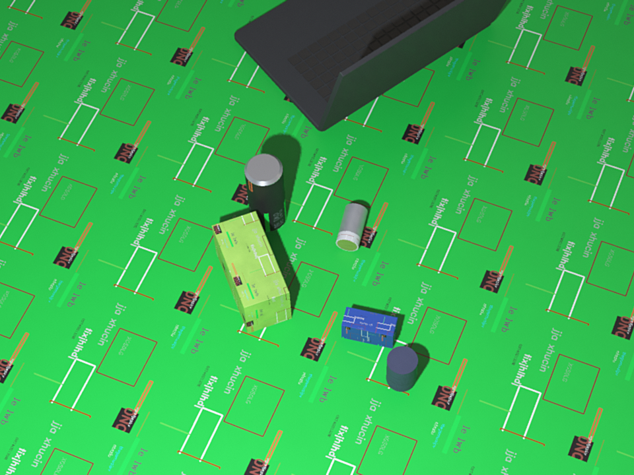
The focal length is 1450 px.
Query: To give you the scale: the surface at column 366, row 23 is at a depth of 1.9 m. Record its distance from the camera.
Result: 1.9 m
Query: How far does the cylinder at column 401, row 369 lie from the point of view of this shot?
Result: 1.61 m
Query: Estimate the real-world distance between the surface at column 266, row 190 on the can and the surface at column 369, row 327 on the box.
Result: 0.2 m
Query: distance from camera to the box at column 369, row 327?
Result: 1.65 m
